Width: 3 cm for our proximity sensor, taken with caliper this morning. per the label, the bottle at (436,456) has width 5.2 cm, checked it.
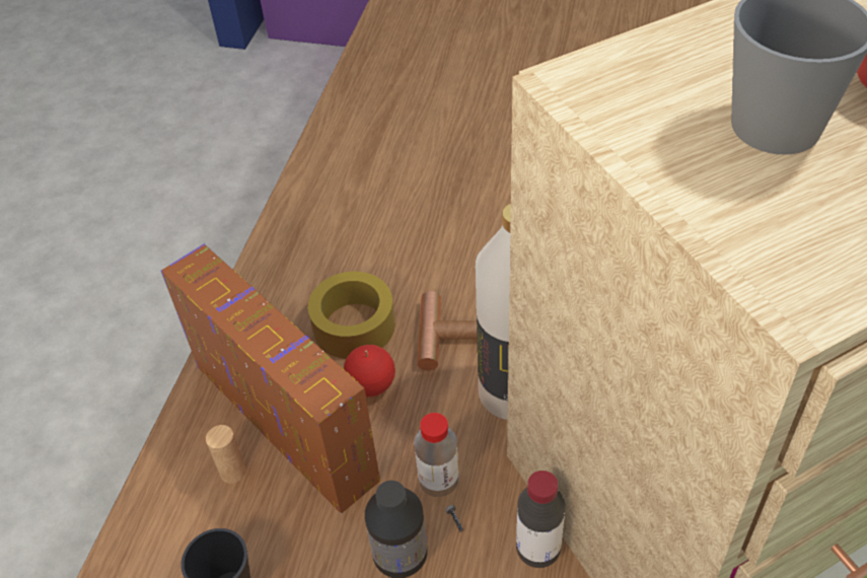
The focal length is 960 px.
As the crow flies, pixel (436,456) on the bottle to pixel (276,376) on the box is 23 cm.
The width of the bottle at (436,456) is 5.2 cm.
